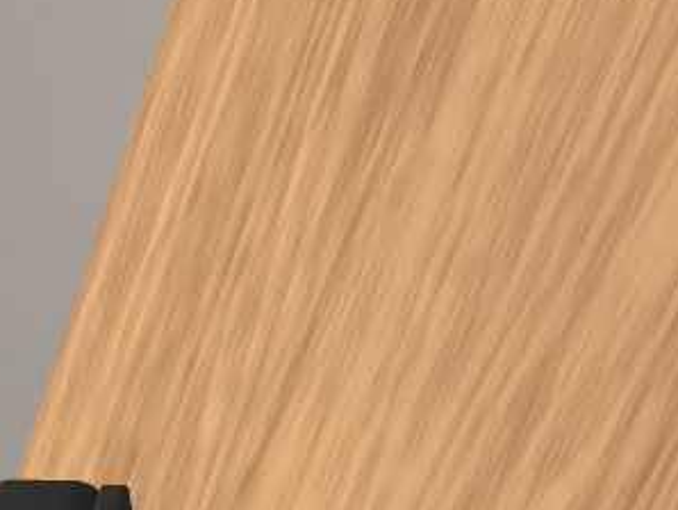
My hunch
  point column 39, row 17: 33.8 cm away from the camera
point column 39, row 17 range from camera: 114.7 cm
